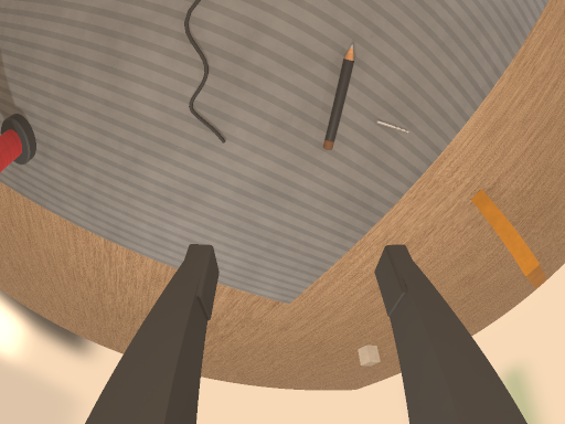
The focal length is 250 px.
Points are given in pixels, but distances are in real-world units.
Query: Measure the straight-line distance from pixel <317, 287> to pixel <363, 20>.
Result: about 166.4 centimetres
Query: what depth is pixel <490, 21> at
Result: about 17.6 centimetres
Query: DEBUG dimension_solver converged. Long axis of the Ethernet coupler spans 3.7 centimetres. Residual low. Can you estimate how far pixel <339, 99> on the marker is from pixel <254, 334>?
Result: about 235.1 centimetres
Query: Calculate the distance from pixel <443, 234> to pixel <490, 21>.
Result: about 150 centimetres
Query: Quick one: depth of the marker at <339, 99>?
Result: about 25.4 centimetres
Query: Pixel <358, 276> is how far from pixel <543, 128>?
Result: about 160.8 centimetres
